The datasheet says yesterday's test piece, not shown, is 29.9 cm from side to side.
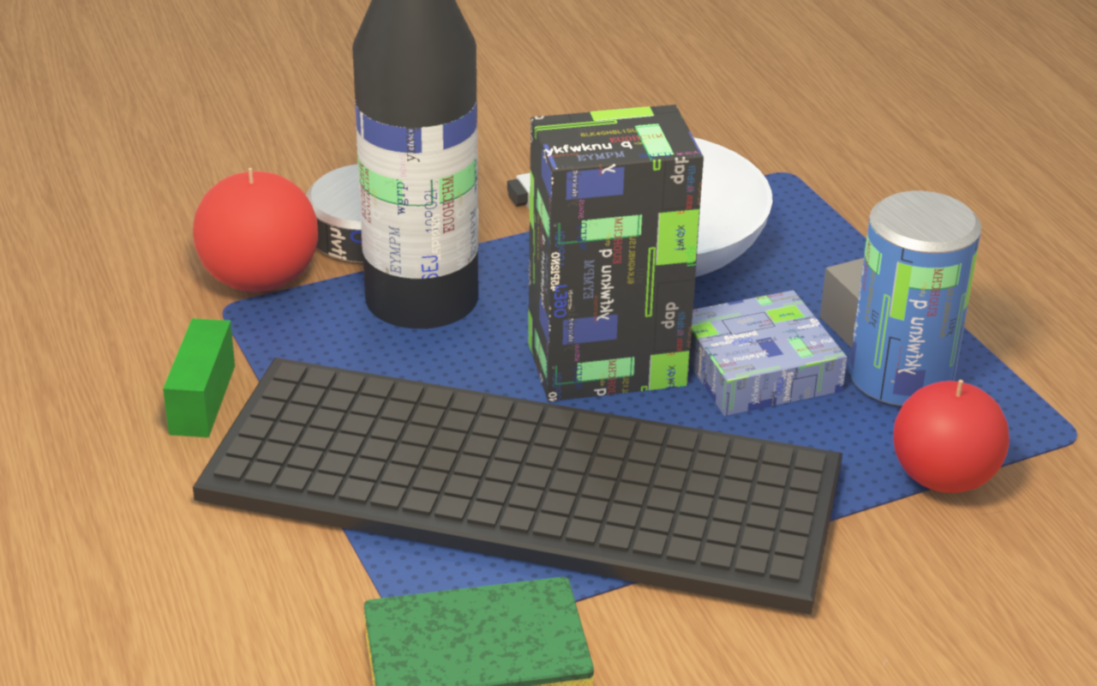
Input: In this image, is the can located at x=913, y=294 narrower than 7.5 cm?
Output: Yes.
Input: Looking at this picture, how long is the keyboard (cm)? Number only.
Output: 35.7
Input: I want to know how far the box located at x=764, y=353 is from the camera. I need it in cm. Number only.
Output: 116.5
